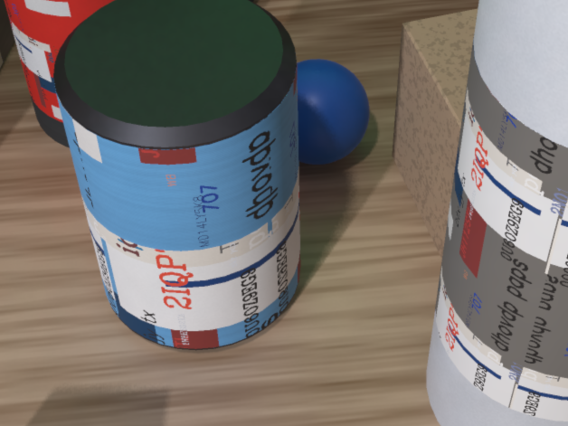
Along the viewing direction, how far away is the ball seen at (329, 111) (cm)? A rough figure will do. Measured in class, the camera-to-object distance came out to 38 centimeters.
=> 38
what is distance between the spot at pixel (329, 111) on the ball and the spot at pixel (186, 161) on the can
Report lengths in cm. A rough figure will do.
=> 11
